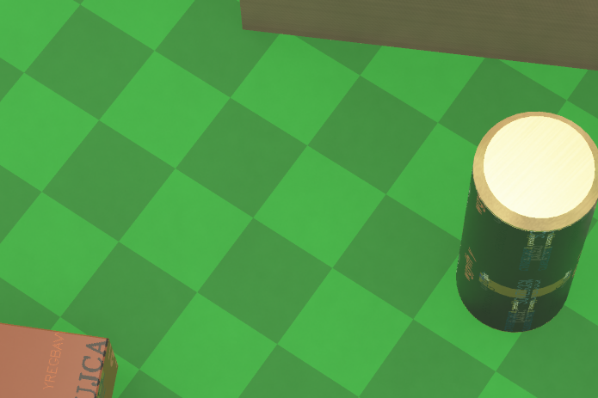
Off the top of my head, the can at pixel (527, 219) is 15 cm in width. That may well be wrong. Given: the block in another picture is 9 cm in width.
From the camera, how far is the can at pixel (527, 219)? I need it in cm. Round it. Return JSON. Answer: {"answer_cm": 79}
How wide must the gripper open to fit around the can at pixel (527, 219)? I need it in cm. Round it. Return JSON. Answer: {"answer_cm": 5}
